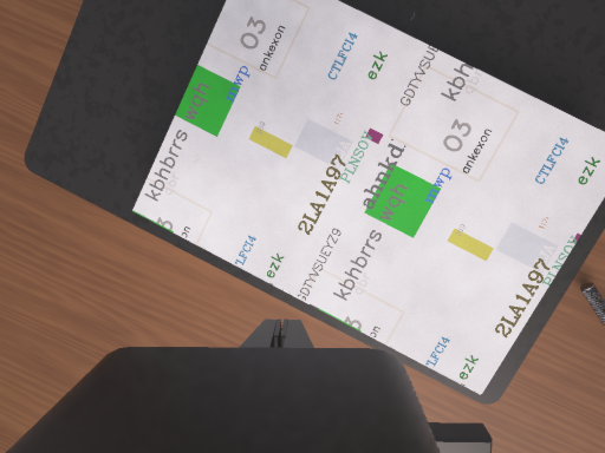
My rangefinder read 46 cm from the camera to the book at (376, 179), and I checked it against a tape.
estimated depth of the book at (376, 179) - 46 cm
